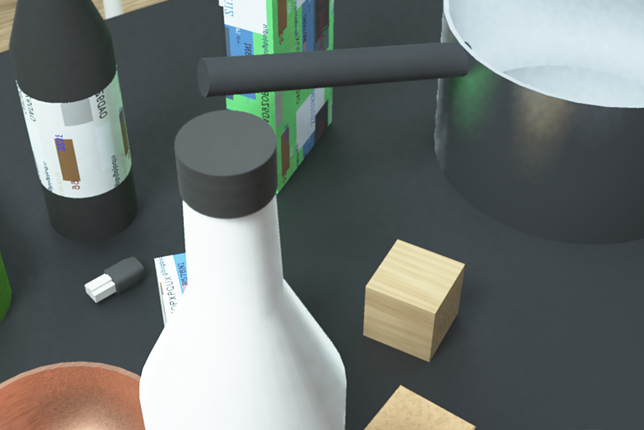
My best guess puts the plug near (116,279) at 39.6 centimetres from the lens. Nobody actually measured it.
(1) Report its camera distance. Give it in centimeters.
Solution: 67 centimeters
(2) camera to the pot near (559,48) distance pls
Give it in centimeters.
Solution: 83.6 centimeters
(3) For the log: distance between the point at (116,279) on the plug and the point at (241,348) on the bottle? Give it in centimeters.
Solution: 33.2 centimeters
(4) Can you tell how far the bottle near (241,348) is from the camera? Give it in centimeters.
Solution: 35.4 centimeters
